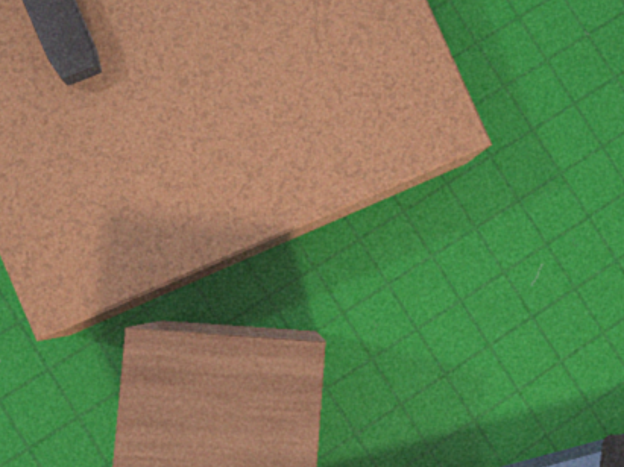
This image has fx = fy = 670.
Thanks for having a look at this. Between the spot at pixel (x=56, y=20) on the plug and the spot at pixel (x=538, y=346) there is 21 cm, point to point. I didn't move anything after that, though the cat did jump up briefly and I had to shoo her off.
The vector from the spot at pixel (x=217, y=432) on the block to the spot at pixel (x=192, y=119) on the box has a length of 10.3 cm.
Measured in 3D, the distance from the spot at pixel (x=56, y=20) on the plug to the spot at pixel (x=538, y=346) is 21 cm.
